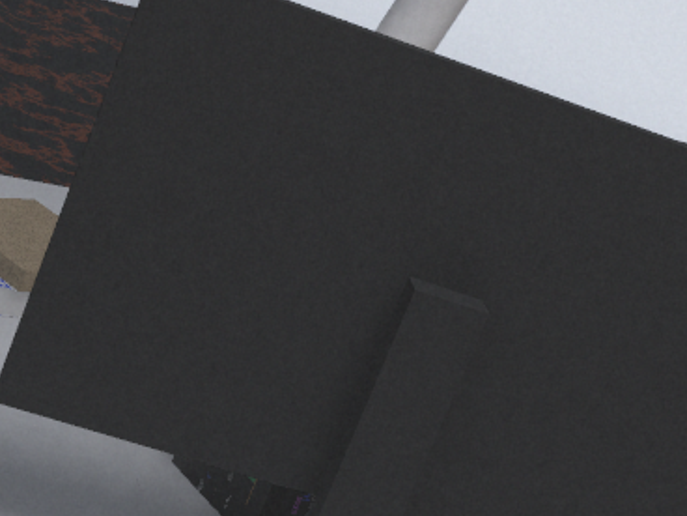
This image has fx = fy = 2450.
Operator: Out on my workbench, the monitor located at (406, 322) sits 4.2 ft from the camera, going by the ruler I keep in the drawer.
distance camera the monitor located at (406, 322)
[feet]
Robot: 4.2 ft.
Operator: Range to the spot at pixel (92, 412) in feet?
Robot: 4.3 ft.
